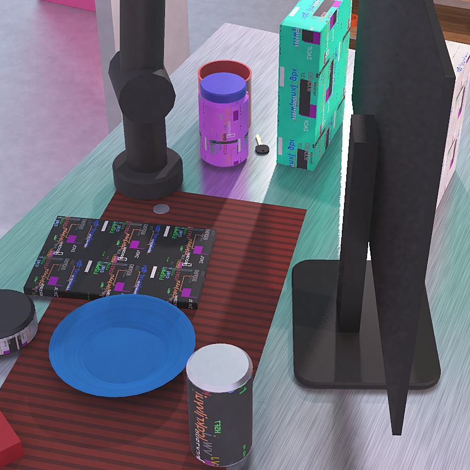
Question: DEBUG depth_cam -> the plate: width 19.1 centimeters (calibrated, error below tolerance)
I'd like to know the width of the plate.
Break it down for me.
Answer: Actual size = 19.1 cm, as given
So the width is 19.1 cm.
